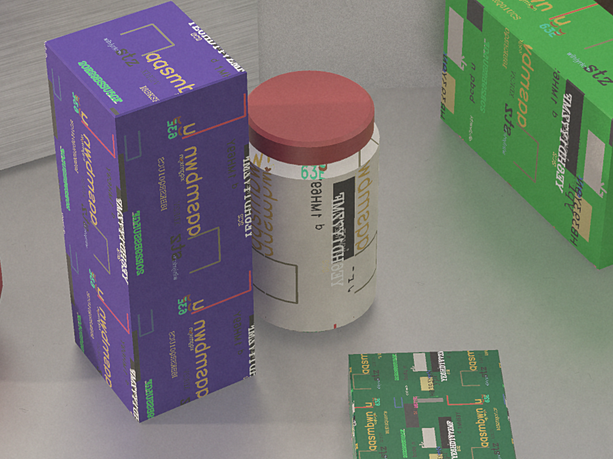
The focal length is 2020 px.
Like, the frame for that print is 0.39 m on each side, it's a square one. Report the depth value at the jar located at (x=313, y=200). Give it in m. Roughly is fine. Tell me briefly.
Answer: Roughly 1.02 m.
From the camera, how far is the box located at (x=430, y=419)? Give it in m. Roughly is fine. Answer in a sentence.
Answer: The depth is 0.99 m.
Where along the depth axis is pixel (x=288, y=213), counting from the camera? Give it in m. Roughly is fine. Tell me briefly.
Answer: Somewhere near 1.03 m.
